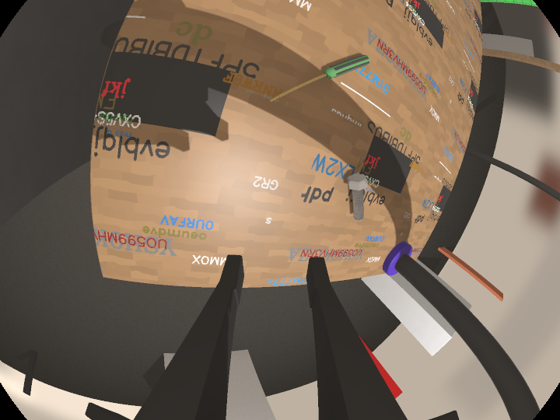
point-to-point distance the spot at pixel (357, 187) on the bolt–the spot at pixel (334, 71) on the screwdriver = 14 cm
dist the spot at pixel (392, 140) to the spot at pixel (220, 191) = 25 cm
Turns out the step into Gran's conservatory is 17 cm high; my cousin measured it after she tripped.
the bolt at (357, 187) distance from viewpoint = 25 cm
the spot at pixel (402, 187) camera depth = 32 cm
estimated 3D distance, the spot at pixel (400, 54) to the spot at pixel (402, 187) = 23 cm
